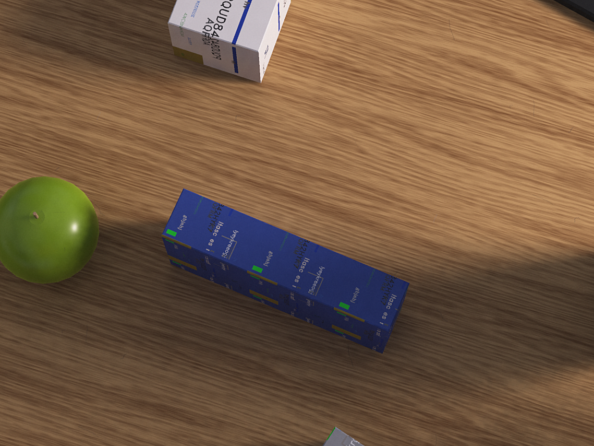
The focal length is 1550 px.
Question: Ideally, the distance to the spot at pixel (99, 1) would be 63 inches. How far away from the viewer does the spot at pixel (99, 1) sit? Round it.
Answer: About 50 inches.

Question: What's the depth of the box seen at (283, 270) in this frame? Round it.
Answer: About 44 inches.

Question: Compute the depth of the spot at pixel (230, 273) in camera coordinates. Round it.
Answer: About 45 inches.

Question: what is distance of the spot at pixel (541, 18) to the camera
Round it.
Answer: About 50 inches.

